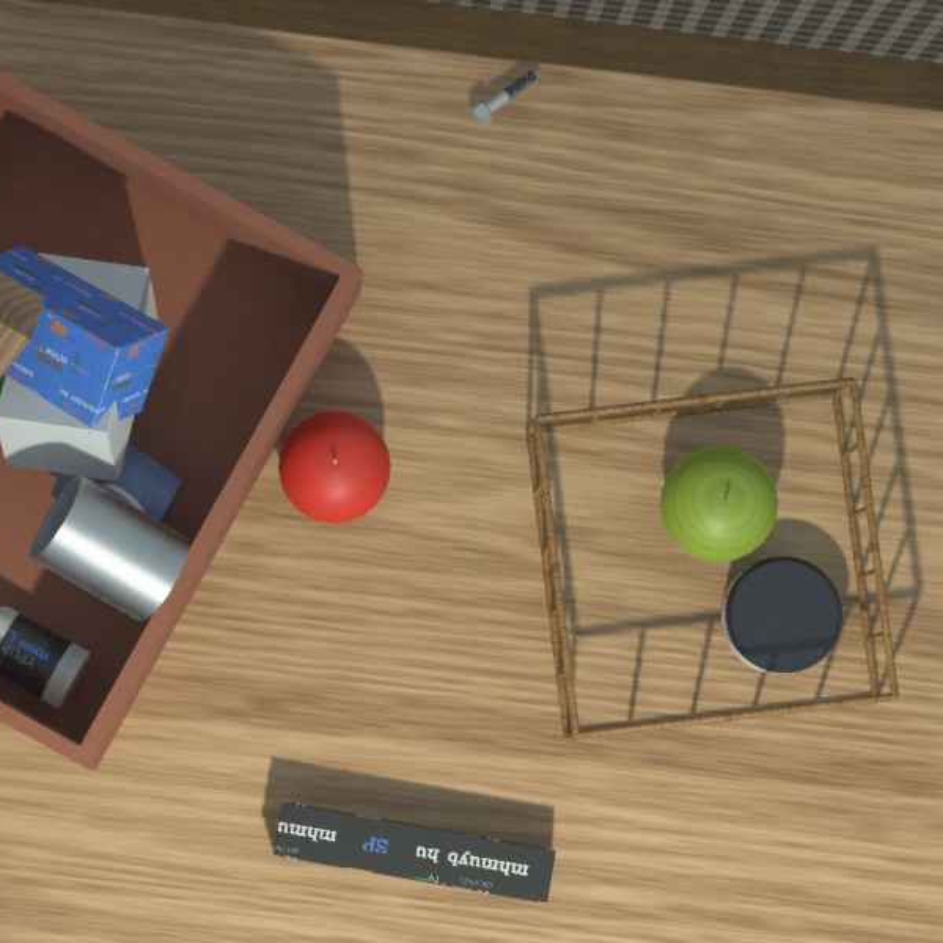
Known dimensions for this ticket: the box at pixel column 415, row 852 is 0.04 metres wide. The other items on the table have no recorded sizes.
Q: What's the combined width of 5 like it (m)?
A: 0.2 metres
